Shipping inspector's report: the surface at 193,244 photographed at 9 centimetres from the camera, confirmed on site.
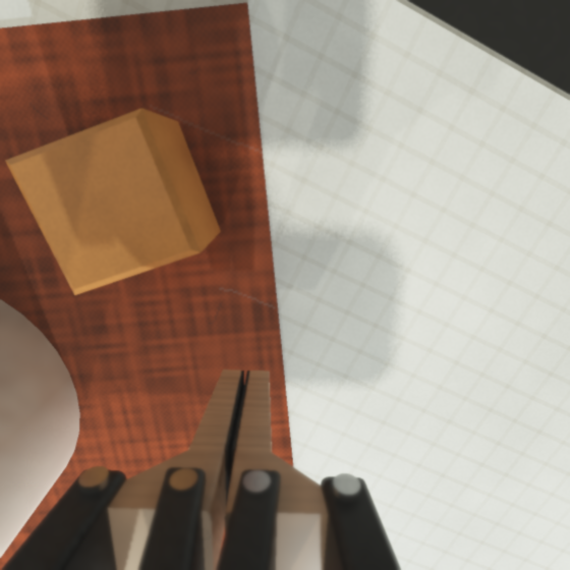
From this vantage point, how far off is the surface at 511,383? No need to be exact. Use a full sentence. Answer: Measured from the camera, the surface at 511,383 is 14 centimetres away.
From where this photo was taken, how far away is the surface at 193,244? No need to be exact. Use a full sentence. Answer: In camera coordinates, the surface at 193,244 has a depth of 9 centimetres.
